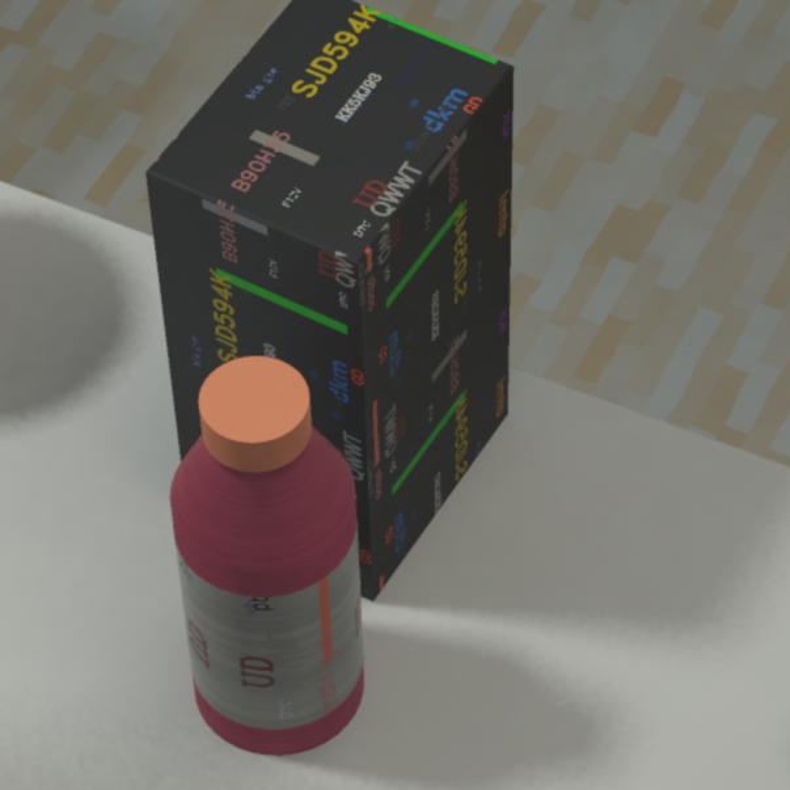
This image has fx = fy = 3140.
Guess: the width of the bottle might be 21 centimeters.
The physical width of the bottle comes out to 5.1 centimeters.
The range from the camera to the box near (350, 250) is 85.1 centimeters.
